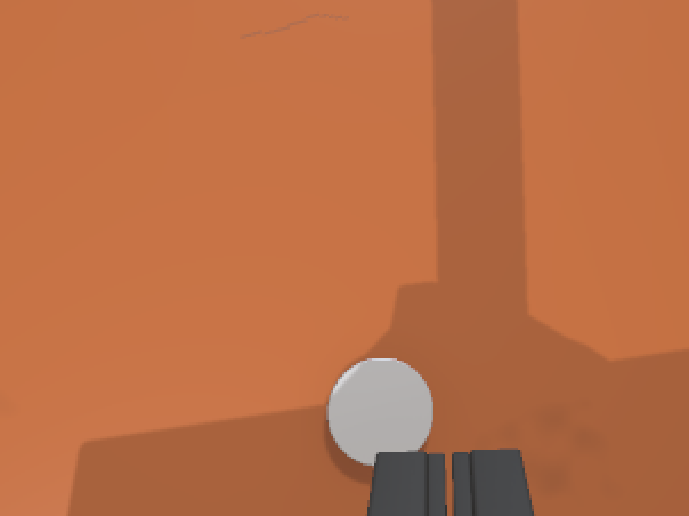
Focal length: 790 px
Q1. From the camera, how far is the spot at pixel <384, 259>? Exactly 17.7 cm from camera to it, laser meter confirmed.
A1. 17.7 cm

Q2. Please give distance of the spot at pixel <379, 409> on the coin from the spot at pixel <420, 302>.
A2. 2.5 cm

